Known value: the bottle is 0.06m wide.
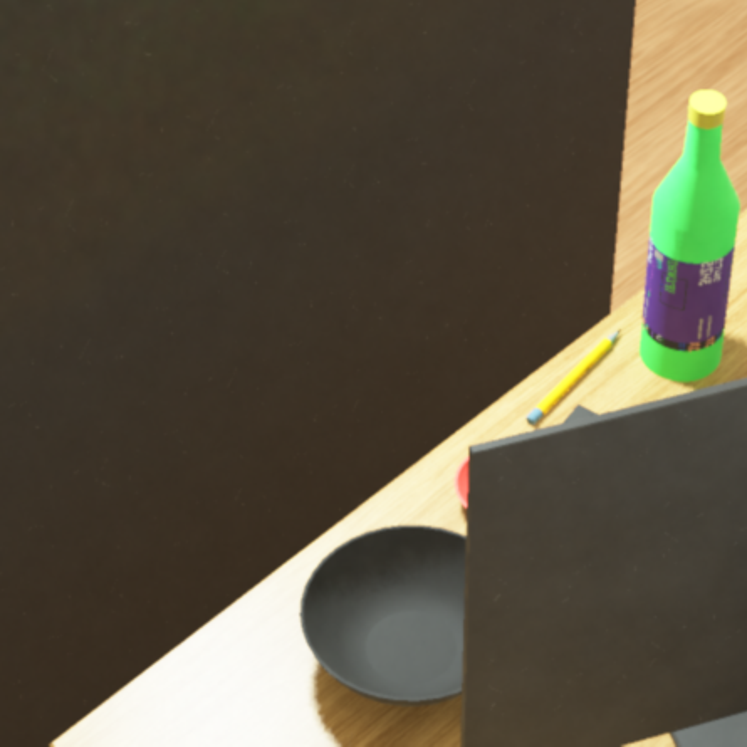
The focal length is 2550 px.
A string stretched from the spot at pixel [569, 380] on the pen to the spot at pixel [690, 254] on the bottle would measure 0.14m.
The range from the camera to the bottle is 1.75m.
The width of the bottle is 0.06m.
